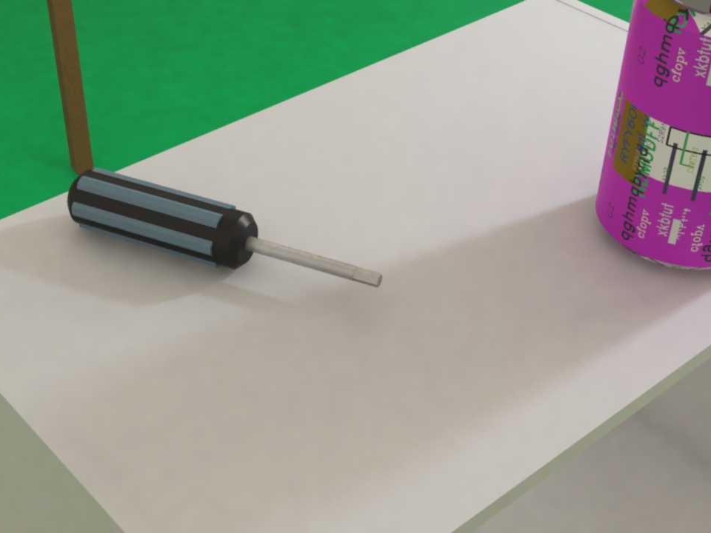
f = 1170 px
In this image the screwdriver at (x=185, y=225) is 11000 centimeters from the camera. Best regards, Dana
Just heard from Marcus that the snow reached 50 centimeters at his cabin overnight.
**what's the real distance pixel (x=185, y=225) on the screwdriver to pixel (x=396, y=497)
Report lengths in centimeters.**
14.3 centimeters

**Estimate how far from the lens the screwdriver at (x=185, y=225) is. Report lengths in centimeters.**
I think there's been a mix-up: it looks like 45.2 centimeters, not 11000 centimeters.

